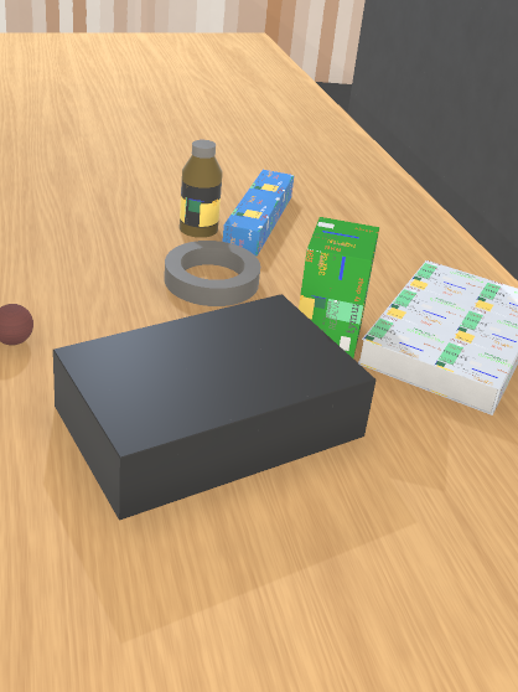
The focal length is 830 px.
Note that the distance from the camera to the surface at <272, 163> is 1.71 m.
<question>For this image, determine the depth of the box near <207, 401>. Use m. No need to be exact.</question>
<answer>0.92</answer>
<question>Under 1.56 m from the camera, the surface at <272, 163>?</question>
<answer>No.</answer>
